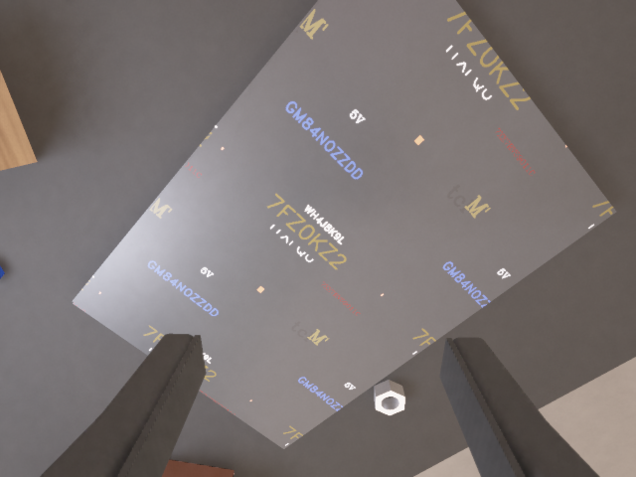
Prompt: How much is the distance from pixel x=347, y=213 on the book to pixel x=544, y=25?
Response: 0.103 m.

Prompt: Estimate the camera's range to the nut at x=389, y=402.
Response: 0.203 m.

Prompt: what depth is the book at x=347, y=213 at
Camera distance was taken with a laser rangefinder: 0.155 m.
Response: 0.155 m.

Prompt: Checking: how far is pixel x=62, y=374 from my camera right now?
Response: 0.209 m.

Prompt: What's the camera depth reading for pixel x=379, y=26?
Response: 0.128 m.

